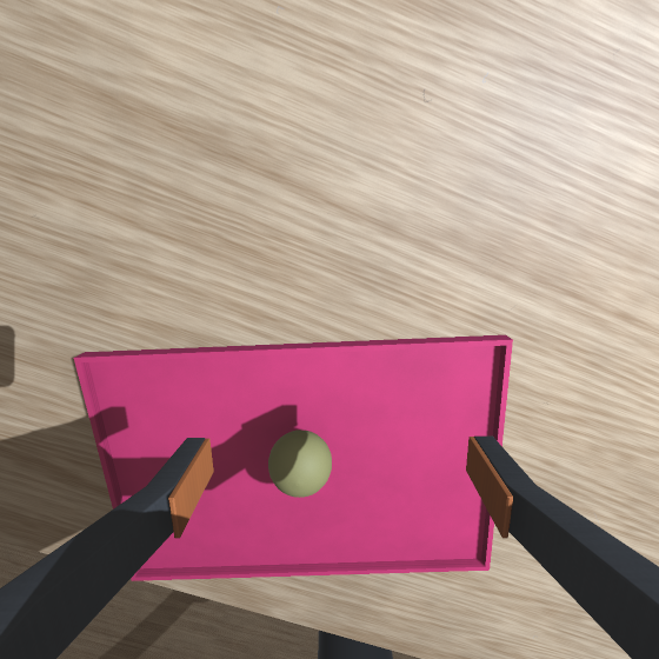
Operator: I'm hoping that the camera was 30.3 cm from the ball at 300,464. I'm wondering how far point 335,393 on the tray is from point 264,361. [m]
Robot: 0.054
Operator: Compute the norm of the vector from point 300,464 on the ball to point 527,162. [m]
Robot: 0.227
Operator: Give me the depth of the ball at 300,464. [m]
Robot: 0.23
